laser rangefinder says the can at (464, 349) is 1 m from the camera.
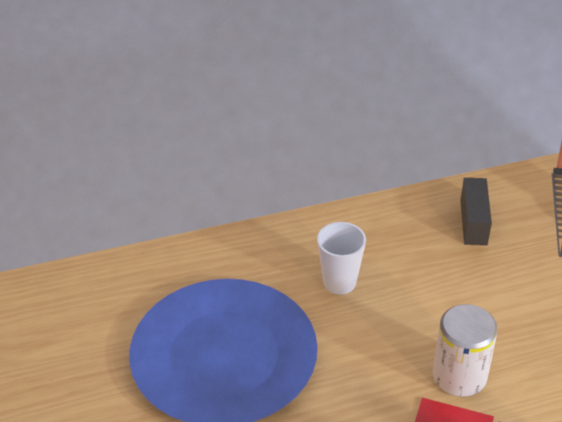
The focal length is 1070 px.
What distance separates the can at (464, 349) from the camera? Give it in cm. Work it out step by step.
Depth = 100.0 cm (given)
So the depth is 100.0 cm.
